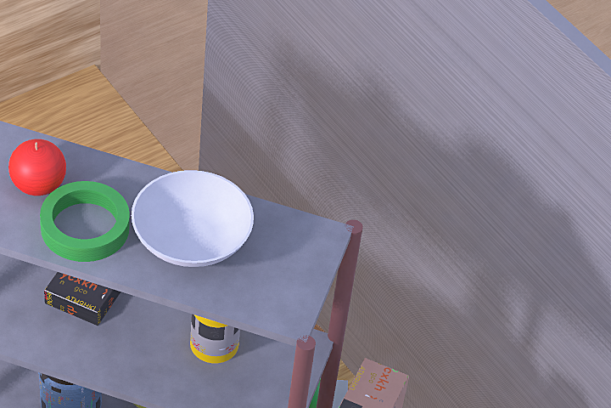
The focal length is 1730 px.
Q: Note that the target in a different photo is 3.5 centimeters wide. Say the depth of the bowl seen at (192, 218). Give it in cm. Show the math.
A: Real span: about 14.1 cm
Edges: (131, 218), (253, 218)
Apparent span = 253 - 131 = 122 px
Depth = focal length * real span / apparent span = 1730 * 14.1 / 122 = 199.9 cm
